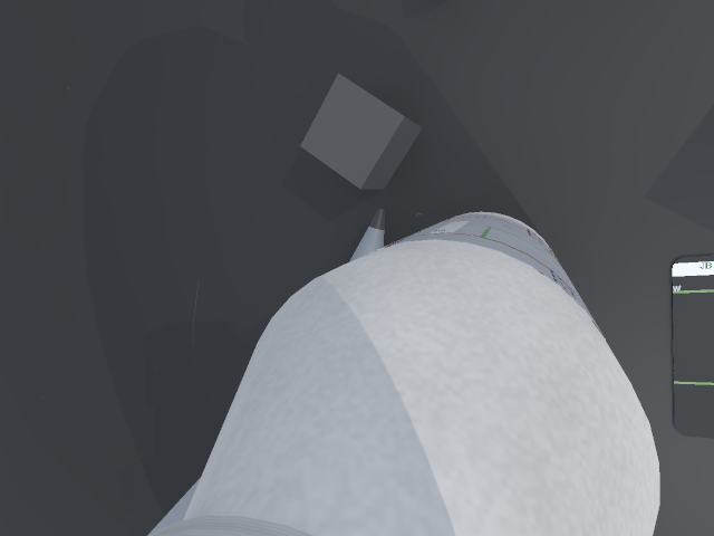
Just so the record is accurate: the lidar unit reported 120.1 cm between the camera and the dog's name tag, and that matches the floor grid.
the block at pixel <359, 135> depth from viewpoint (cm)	11.8
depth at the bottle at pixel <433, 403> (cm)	2.9
